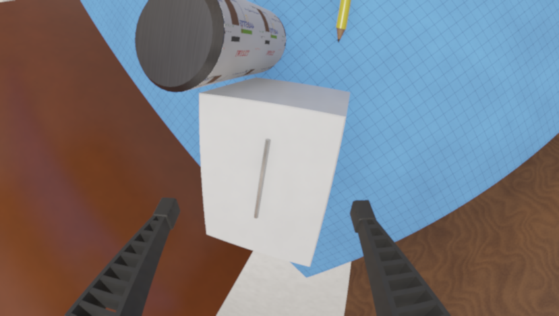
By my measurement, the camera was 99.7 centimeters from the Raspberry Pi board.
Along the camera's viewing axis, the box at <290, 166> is 15 centimeters out.
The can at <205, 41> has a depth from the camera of 10.9 centimeters.
